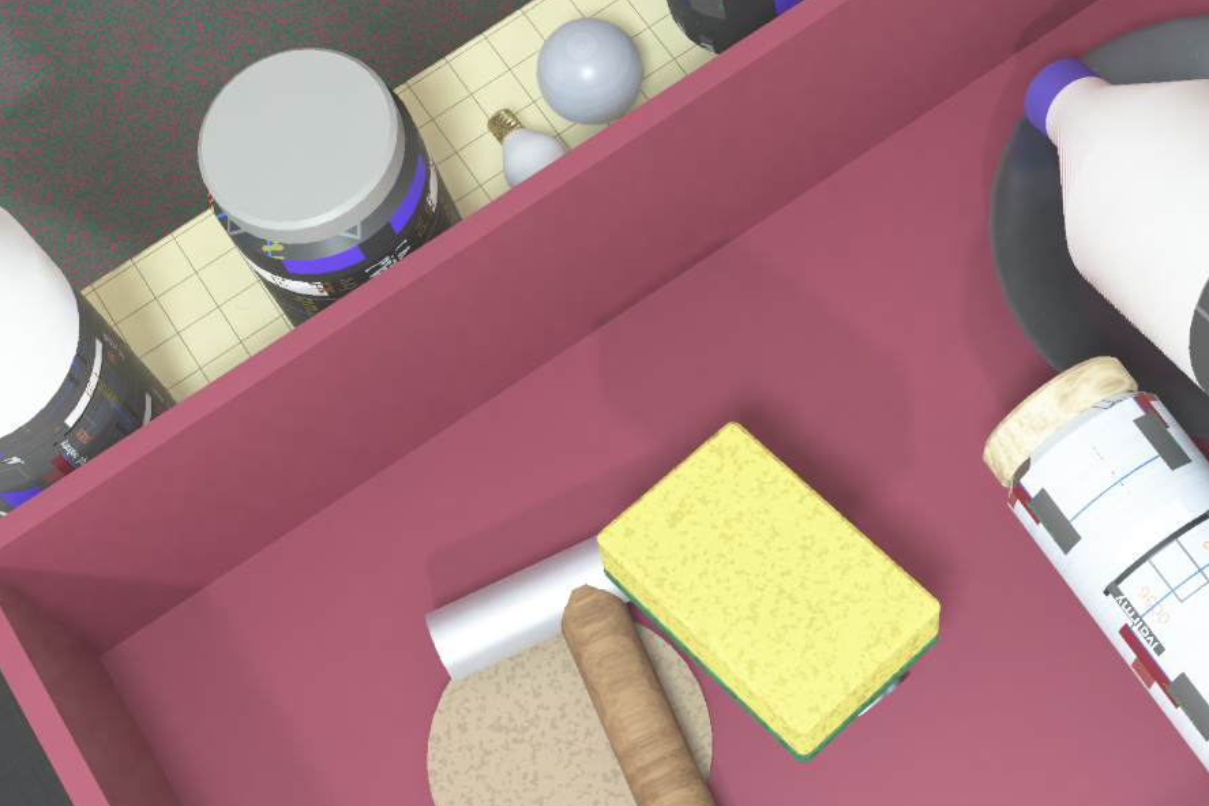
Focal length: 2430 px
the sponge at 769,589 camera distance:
78.9 centimeters
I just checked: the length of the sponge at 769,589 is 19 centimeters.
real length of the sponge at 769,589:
19 centimeters
